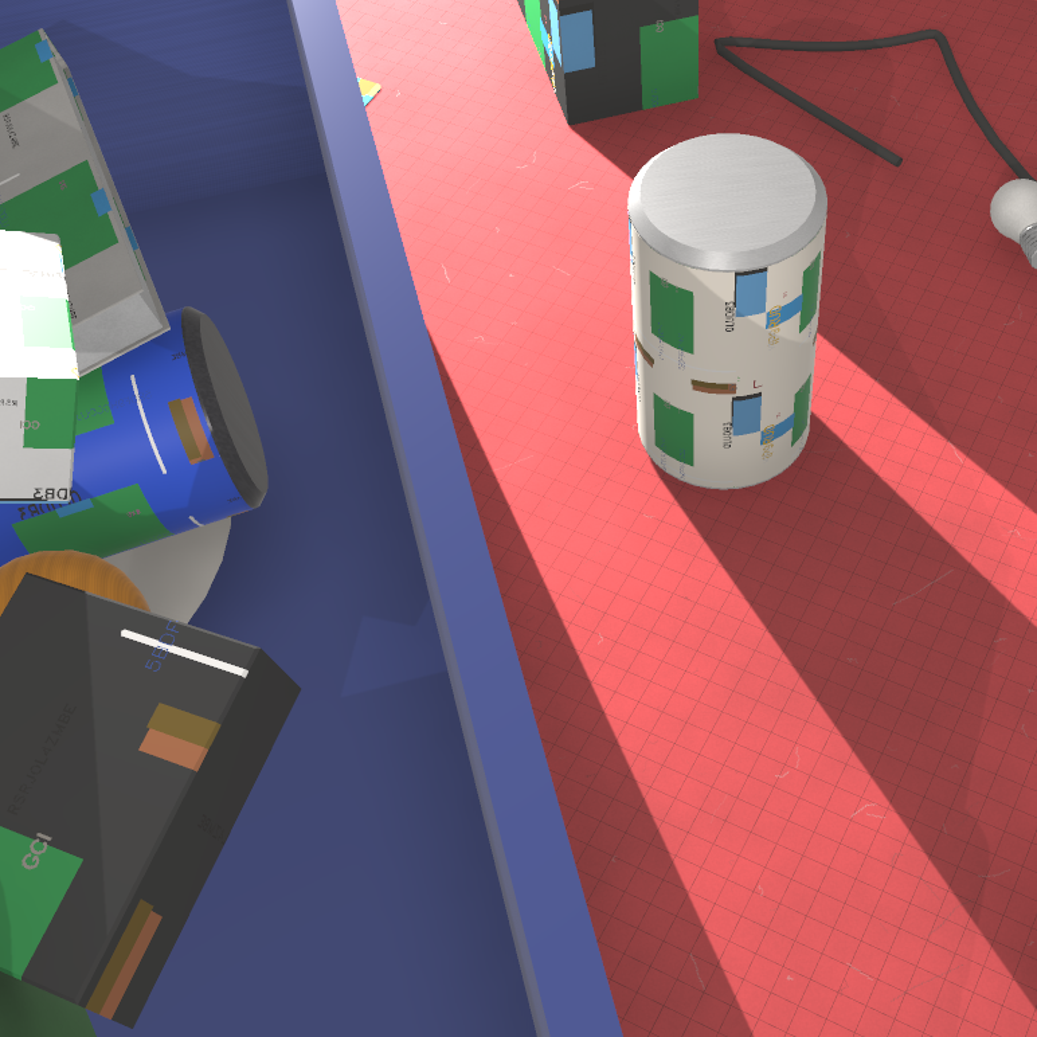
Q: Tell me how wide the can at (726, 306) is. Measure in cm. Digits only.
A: 6.3
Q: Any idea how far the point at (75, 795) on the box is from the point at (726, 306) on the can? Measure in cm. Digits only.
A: 26
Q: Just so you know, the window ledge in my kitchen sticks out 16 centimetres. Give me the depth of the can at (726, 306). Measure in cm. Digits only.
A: 53.7
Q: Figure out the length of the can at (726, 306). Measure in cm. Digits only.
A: 13.1
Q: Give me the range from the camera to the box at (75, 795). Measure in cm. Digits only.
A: 37.6
